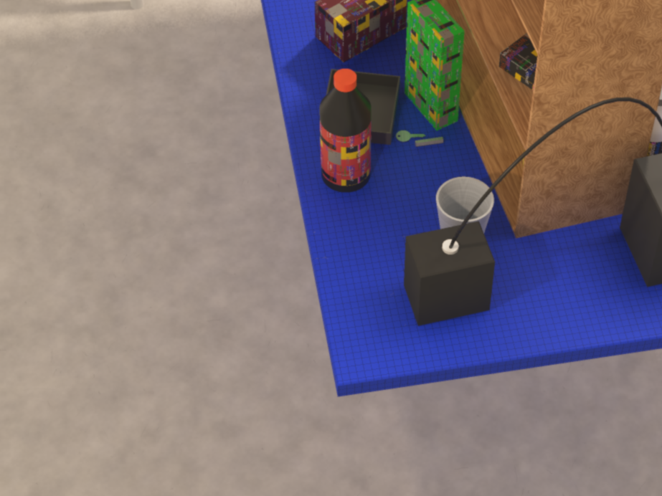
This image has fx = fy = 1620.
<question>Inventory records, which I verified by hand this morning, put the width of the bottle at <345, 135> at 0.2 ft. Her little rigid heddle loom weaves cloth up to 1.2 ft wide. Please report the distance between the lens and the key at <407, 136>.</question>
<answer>6.9 ft</answer>
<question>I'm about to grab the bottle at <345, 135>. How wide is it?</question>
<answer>0.2 ft</answer>
